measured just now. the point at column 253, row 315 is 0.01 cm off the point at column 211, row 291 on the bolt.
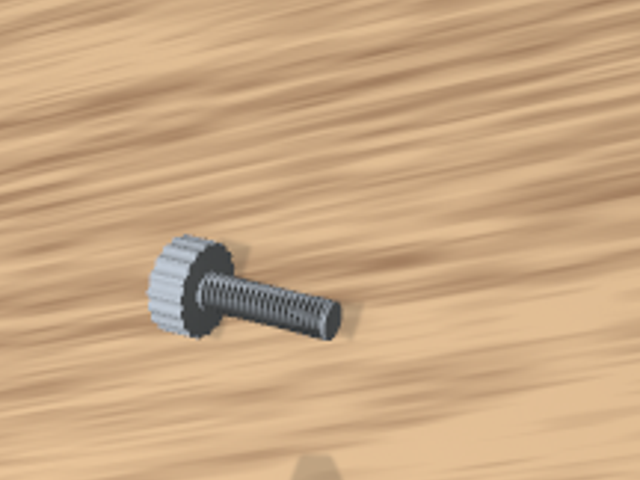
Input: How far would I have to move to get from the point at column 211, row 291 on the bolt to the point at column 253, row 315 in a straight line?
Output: About 0.01 m, going by the photo. Is 0.01 cm a typo?
